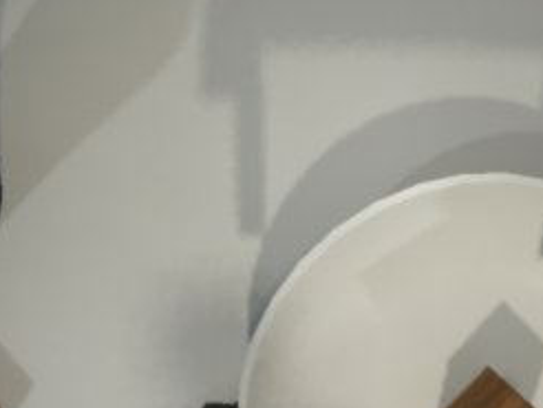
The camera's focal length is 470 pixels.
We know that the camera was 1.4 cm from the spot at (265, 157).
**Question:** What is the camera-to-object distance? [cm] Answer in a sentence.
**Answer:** I think there's been a mix-up: it looks like 19.3 cm, not 1.4 cm.

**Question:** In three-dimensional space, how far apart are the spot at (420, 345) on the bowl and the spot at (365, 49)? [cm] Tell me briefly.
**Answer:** 12.6 cm

